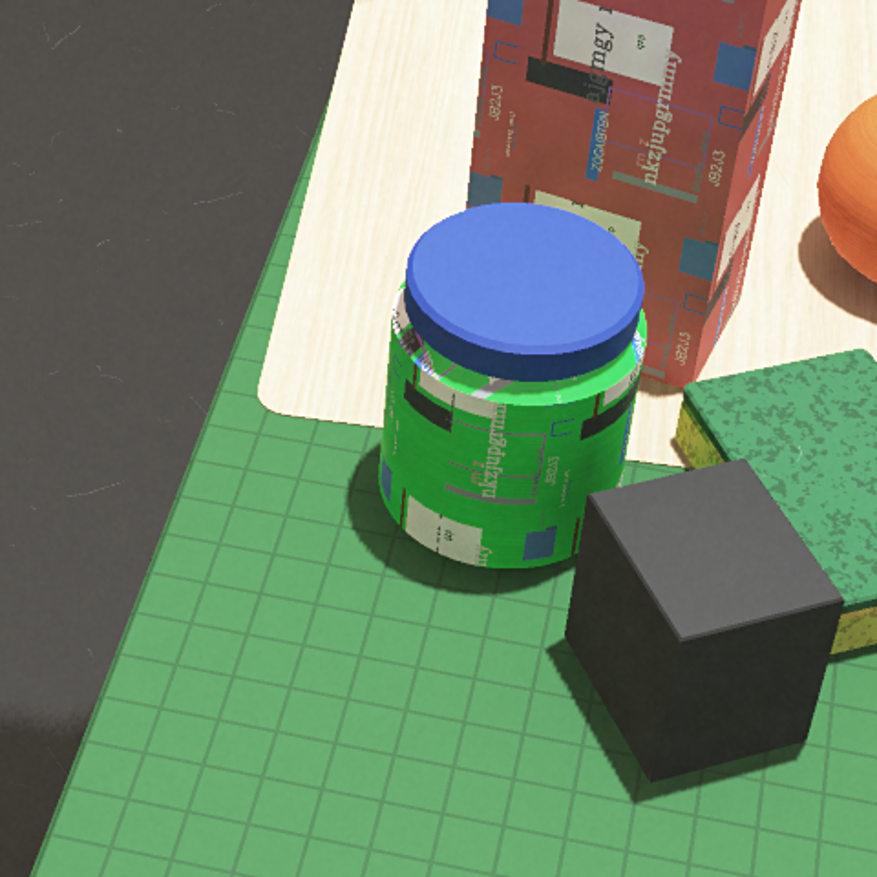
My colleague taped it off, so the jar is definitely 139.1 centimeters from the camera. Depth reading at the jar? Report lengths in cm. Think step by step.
Depth = 139.1 cm (from the question)
There's nothing to calculate: the depth is 139.1 cm.
